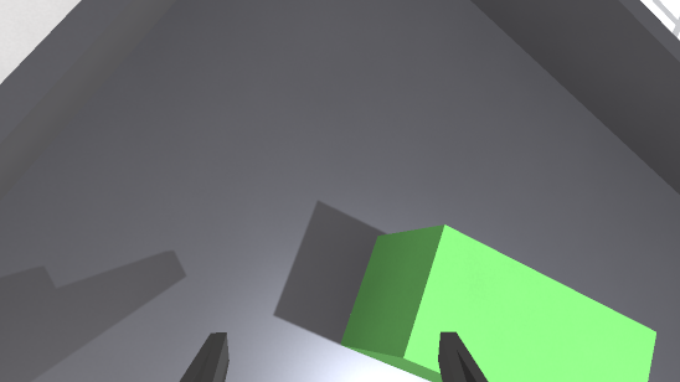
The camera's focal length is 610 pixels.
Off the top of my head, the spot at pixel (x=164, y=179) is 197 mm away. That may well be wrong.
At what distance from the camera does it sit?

About 174 mm

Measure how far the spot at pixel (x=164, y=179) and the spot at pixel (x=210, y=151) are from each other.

About 16 mm

